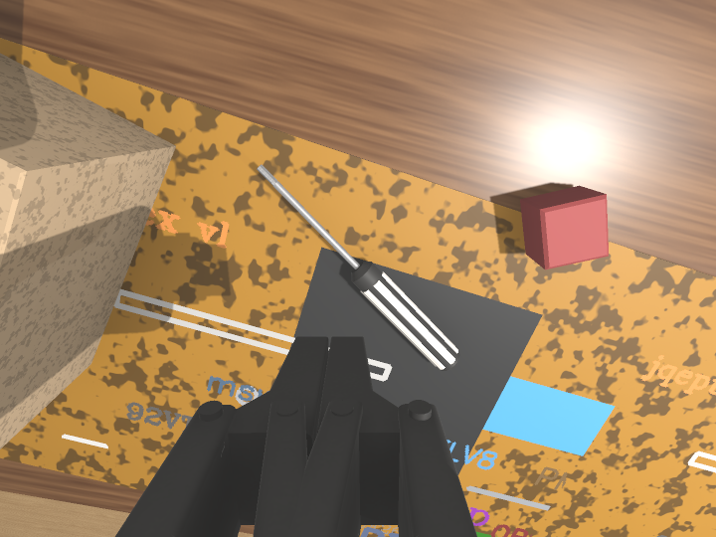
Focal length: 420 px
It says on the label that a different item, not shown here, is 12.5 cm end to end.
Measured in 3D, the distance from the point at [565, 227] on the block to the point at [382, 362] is 11.1 cm.
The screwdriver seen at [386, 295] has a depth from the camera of 19.5 cm.
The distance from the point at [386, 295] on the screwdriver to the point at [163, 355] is 12.4 cm.
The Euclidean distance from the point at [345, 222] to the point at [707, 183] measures 16.9 cm.
